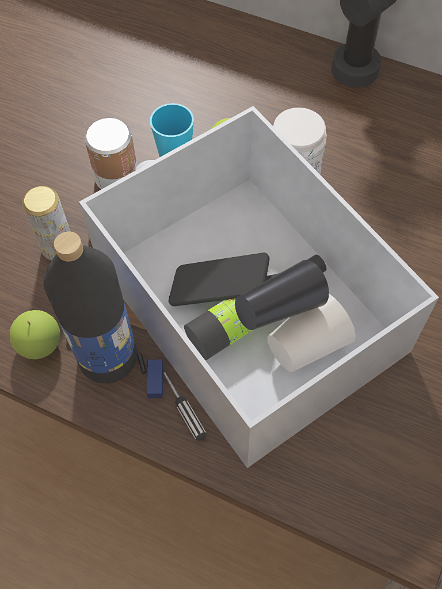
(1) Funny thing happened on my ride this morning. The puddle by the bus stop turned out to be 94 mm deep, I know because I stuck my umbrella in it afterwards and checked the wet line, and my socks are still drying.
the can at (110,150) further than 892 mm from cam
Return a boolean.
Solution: True
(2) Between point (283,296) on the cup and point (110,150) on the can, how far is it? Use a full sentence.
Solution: Point (110,150) on the can and point (283,296) on the cup are 380 mm apart.
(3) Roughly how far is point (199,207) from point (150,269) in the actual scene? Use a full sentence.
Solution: The Euclidean distance from point (199,207) to point (150,269) measures 138 mm.
